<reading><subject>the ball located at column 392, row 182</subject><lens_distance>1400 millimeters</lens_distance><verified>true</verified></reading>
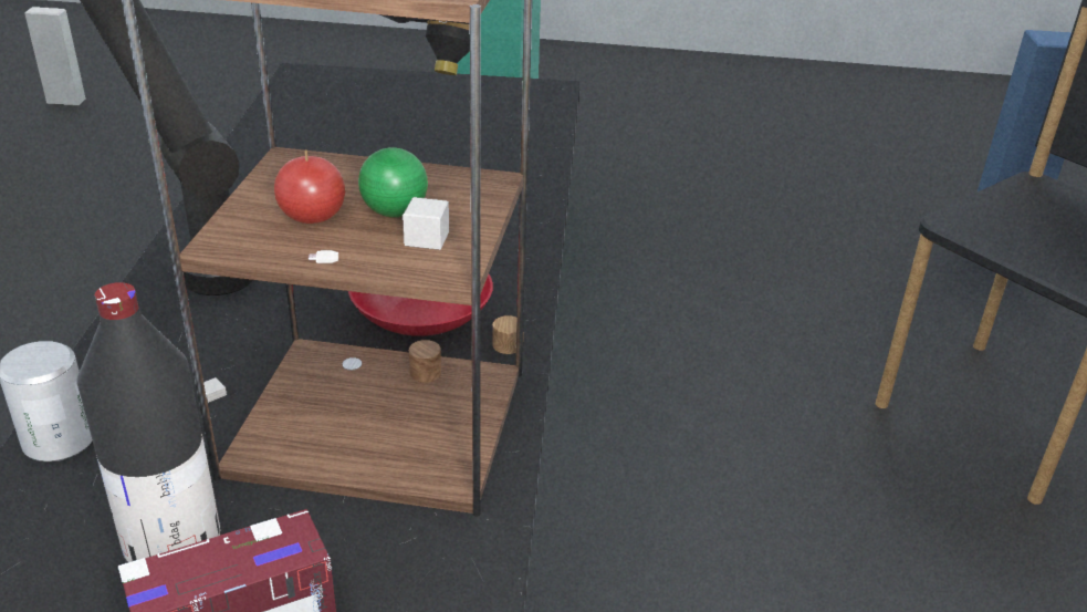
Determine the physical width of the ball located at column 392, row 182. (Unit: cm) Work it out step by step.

Distance = 140.0 cm (as stated)
Edge pixels: (366, 202), (417, 159)
Apparent size = sqrt((417 - 366)^2 + (202 - 159)^2) = 67 px
Focal length: about 1090 px
True size = distance * apparent size / focal length = 140.0 * 67 / 1090 = 8.6 cm
